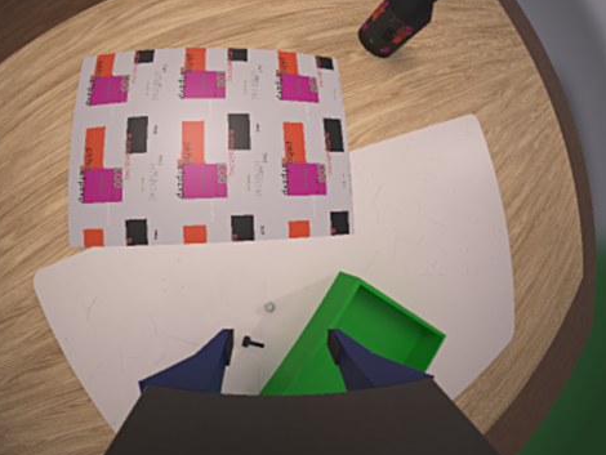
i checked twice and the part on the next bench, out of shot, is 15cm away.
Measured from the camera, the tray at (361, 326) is 30.8cm away.
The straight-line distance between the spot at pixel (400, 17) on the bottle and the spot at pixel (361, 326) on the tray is 35.3cm.
